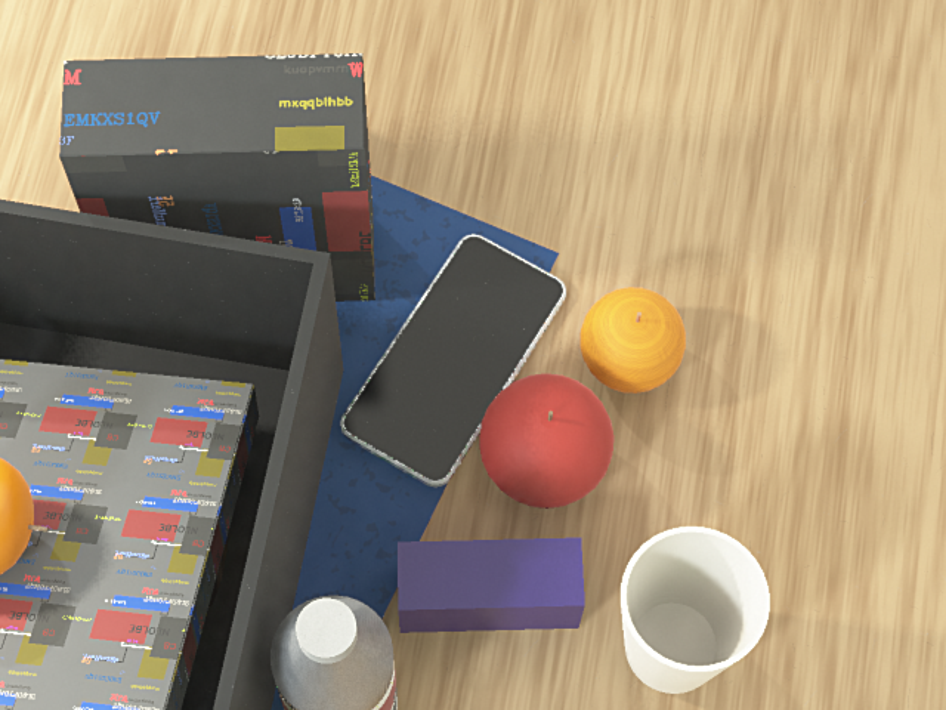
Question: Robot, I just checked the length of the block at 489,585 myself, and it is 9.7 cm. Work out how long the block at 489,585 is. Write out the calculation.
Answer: Physical size = 9.7 cm (as stated)
So the length is 9.7 cm.
